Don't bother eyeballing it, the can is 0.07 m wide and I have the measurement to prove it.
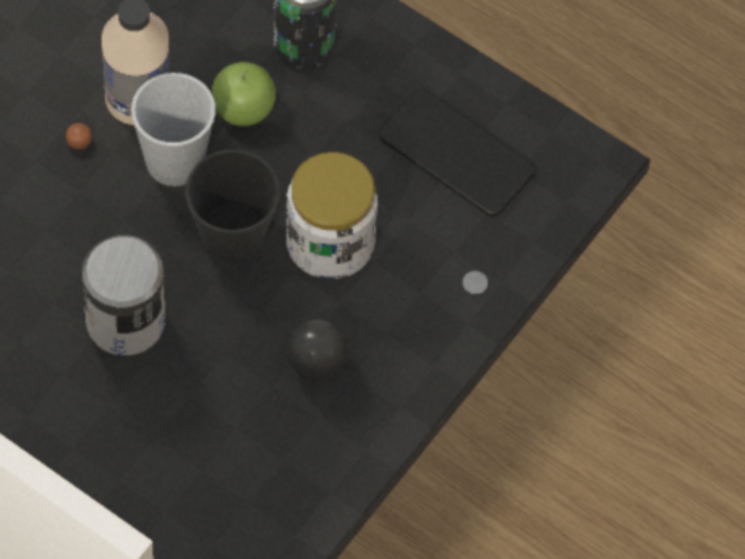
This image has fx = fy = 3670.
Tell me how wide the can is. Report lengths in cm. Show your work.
Real span = 7.0 cm (your figure)
No estimate is needed, so the answer is 7.0 cm.
